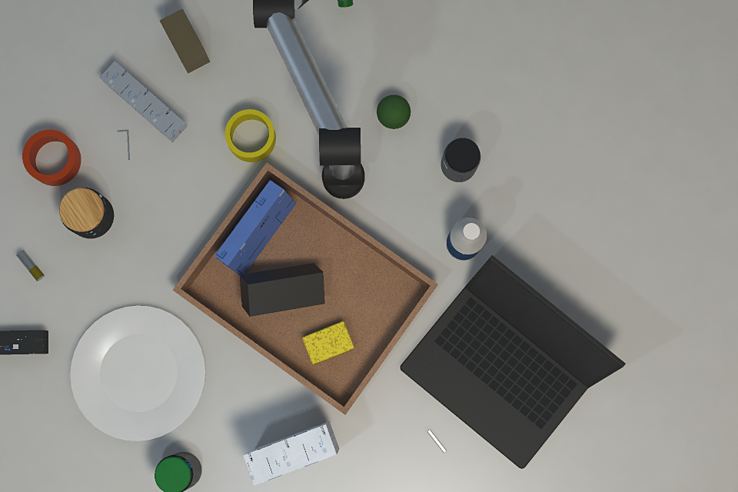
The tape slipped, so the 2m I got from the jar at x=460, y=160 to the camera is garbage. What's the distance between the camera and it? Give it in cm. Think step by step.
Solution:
True size ≈ 6.8 cm
Endpoints: (444, 152), (477, 168)
Apparent size = sqrt((477 - 444)^2 + (168 - 152)^2) = 37 px
Focal length ≈ 1220 px
Distance = focal length * true size / apparent size = 1220 * 6.8 / 37 = 224.2 cm
